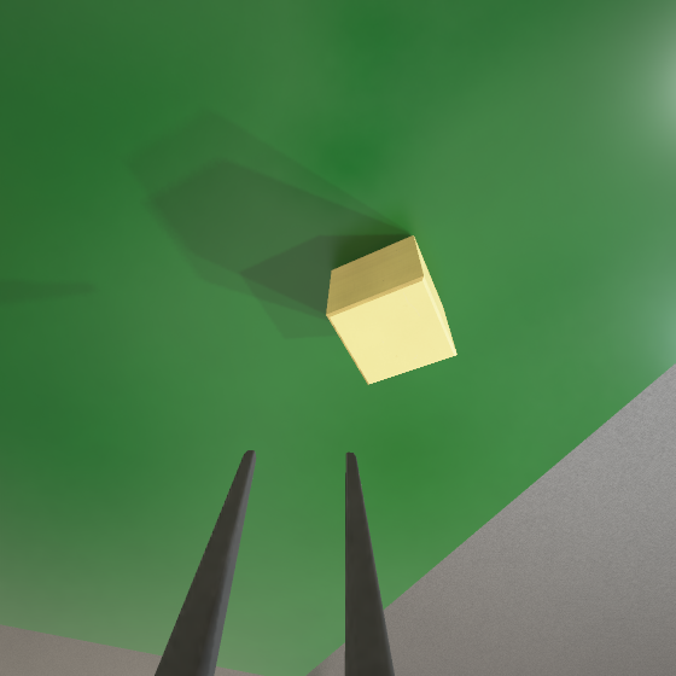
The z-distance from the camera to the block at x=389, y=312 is 0.162 metres.
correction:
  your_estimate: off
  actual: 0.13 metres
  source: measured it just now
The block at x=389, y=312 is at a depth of 0.13 metres.
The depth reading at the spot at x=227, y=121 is 0.13 metres.
